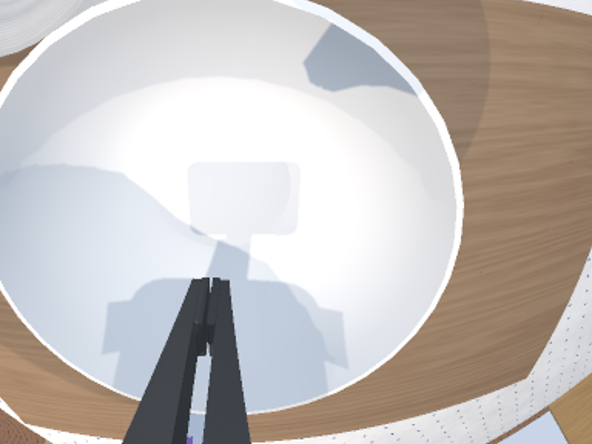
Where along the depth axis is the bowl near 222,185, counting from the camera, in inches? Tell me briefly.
Close to 7.3 in.
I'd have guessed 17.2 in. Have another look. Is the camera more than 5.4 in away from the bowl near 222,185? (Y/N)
Y
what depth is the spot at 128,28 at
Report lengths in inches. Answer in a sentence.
I'd say 3.7 in.
